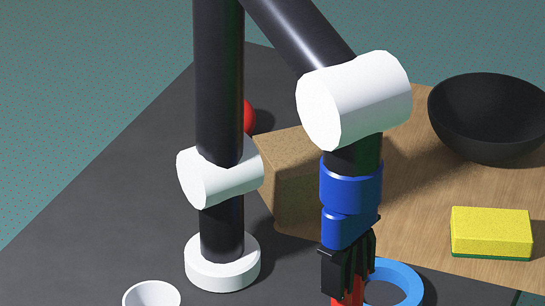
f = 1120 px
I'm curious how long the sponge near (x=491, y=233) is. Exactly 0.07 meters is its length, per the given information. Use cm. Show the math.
Actual span = 7.0 cm (from the question)
There's nothing to calculate: the length is 7.0 cm.
